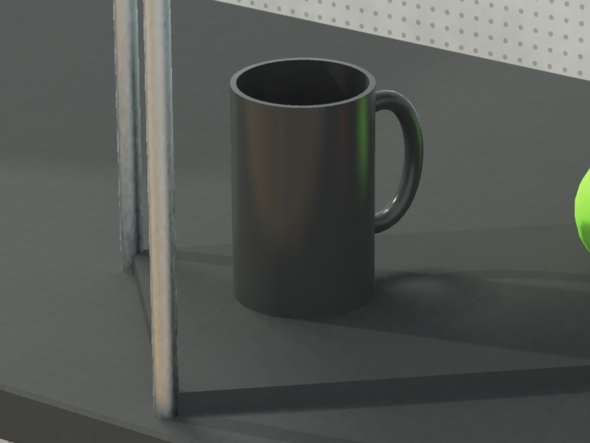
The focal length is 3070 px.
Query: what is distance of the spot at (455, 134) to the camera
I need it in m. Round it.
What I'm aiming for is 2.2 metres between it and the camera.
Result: 1.8
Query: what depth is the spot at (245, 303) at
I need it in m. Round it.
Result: 1.5
